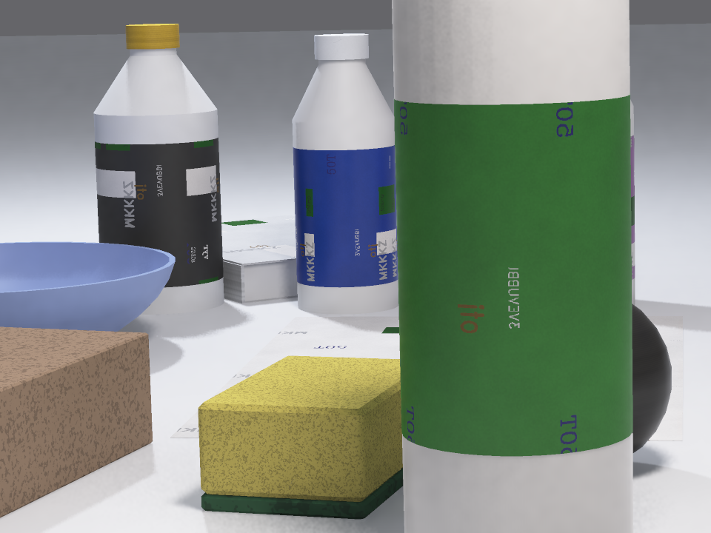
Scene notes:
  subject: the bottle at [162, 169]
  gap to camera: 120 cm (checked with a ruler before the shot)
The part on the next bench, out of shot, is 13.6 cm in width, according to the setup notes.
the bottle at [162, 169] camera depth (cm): 120
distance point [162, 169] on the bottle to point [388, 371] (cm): 40.4
